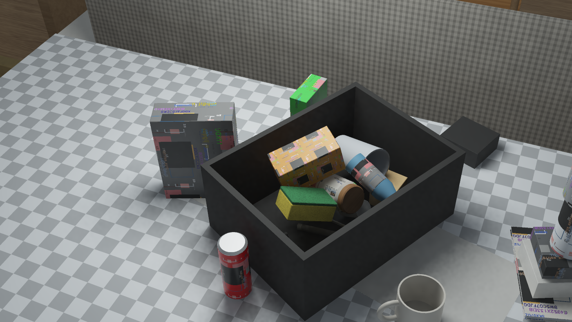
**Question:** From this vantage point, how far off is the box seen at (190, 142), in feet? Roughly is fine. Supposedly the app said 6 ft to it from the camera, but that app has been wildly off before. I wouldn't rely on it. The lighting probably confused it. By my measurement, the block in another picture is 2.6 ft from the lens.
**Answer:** 4 ft

